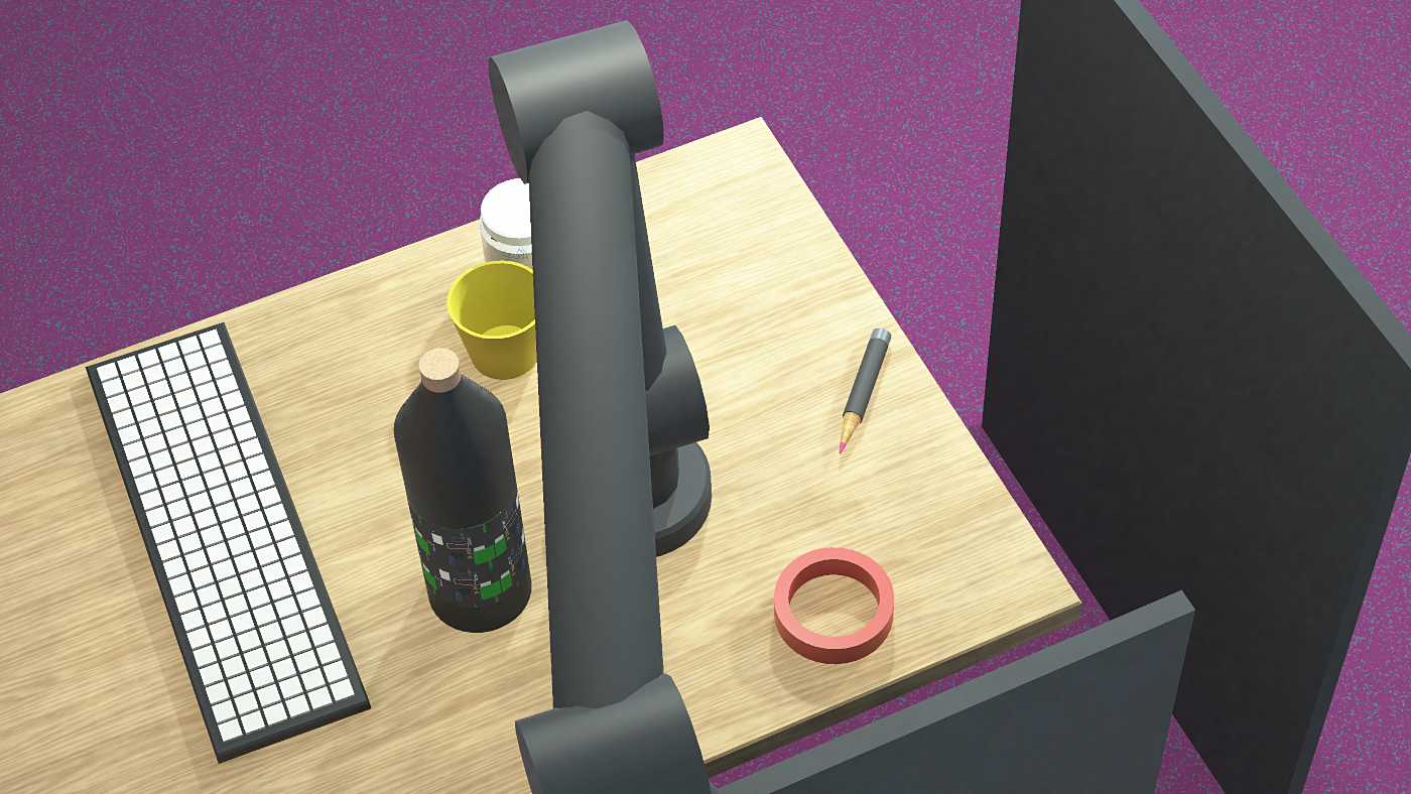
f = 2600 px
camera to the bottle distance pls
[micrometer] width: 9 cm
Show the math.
Physical size: about 9.0 cm (given)
Endpoints: (407, 499), (515, 481)
Apparent size = sqrt((515 - 407)^2 + (499 - 481)^2) = 109 px
Depth = focal length * physical size / apparent size = 2600 * 9.0 / 109 = 214.7 cm
